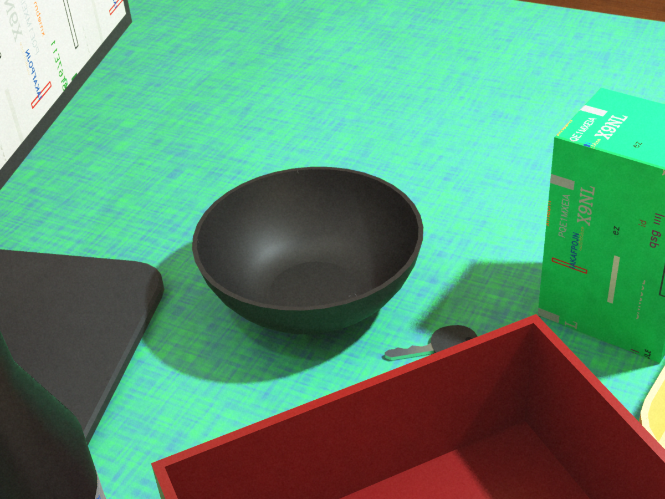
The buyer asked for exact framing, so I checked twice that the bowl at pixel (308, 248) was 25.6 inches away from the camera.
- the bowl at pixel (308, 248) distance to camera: 25.6 inches
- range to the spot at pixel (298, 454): 18.3 inches
